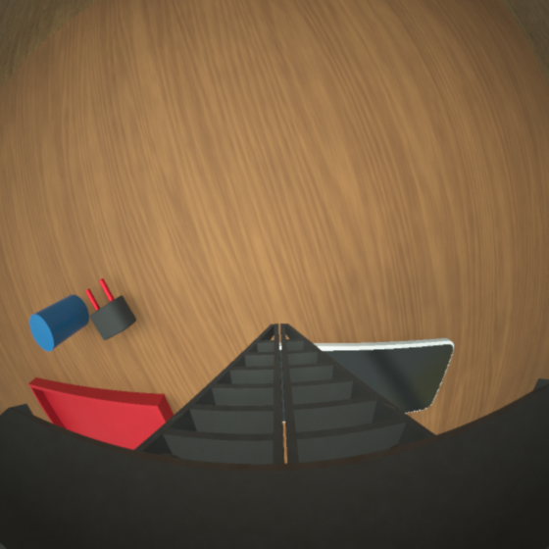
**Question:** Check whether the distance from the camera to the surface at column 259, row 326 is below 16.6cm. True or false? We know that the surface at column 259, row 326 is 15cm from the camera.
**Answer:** true

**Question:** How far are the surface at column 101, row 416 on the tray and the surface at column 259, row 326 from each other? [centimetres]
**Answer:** 19.2cm

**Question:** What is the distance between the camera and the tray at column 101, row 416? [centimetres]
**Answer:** 17.6cm

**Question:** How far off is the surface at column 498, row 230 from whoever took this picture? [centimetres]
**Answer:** 13.2cm

